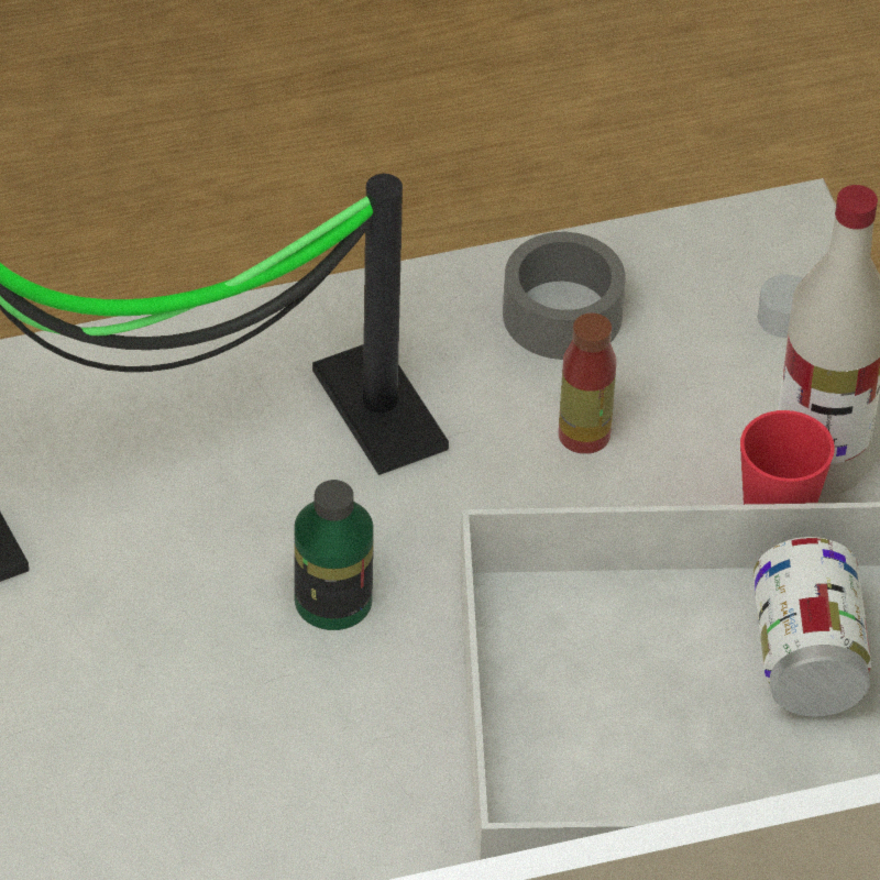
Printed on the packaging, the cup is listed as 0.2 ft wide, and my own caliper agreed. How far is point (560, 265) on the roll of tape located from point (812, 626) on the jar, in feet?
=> 1.3 ft
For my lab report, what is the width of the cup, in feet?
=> 0.2 ft
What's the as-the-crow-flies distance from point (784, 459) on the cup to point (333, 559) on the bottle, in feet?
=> 1.1 ft
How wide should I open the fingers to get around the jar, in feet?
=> 0.2 ft
